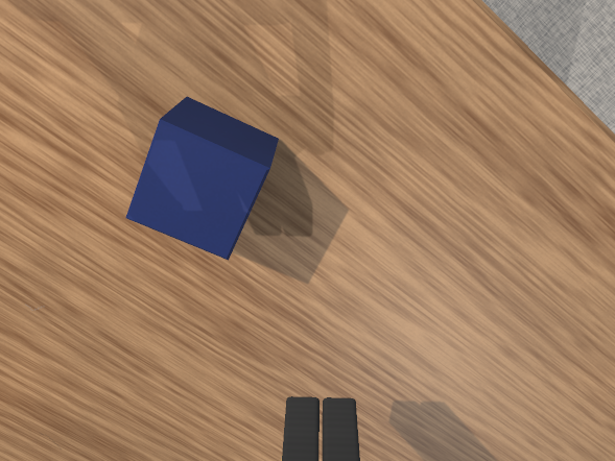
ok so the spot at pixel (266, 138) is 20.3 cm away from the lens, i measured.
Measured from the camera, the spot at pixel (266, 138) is 20.3 cm away.
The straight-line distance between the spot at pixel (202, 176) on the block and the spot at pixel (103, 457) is 20.1 cm.
